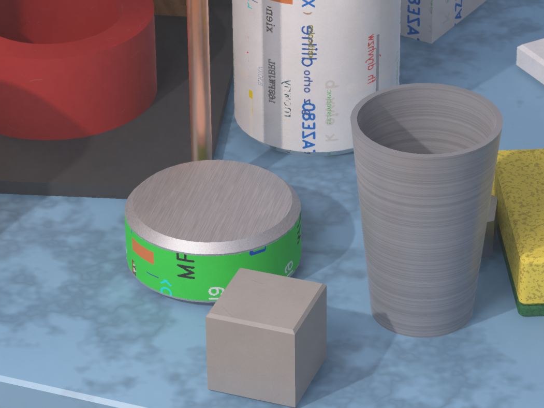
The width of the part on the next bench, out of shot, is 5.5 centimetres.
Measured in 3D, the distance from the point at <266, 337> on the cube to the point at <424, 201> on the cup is 9.3 centimetres.
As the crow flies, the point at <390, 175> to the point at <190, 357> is 12.9 centimetres.
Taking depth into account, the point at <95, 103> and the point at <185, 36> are 12 centimetres apart.
